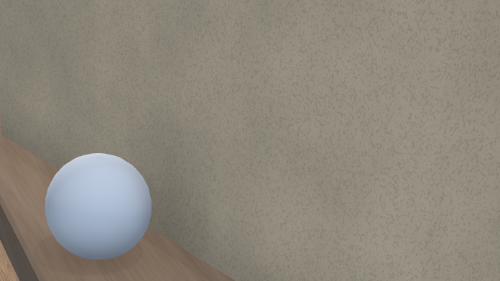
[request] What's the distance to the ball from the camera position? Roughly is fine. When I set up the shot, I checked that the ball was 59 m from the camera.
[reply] I think there's been a mix-up: it looks like 59 cm, not 59 m.
